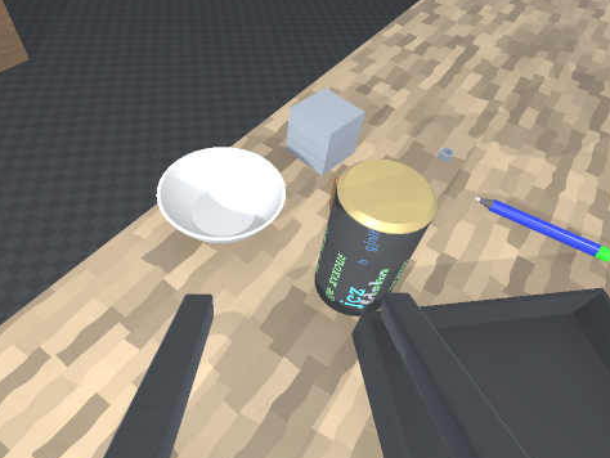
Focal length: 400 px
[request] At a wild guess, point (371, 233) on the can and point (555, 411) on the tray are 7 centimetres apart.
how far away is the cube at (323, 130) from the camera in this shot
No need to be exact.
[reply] 40 centimetres
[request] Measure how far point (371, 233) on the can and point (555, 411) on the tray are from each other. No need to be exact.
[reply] 21 centimetres
